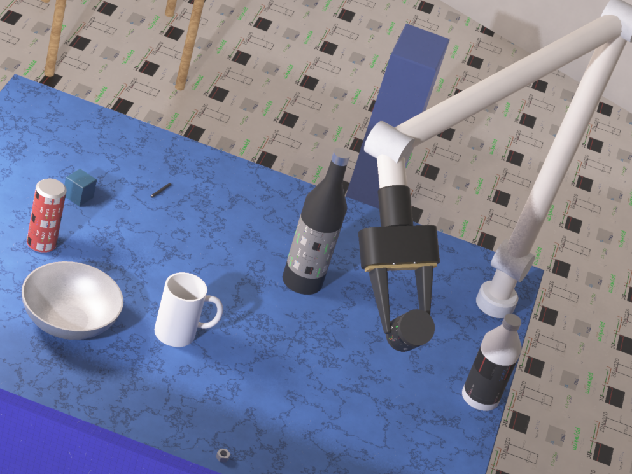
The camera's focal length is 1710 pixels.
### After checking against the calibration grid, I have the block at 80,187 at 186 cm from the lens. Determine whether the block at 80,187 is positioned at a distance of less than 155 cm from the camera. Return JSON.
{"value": false}

